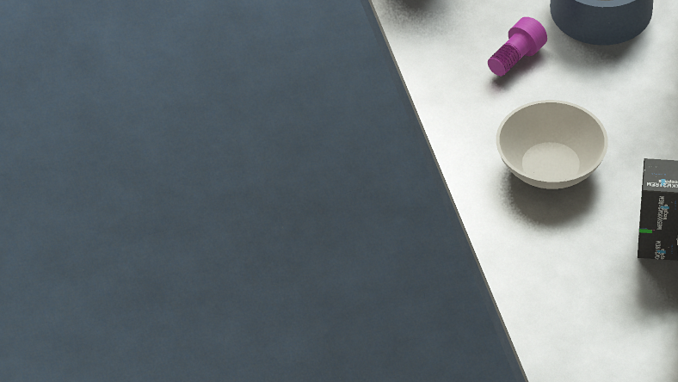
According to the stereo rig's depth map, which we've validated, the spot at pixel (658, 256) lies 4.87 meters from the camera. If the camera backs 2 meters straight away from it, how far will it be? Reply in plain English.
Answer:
That comes to 6.87 meters.
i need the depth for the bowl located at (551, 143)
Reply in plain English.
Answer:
Relative to the camera, the bowl located at (551, 143) sits at a depth of 4.97 meters.
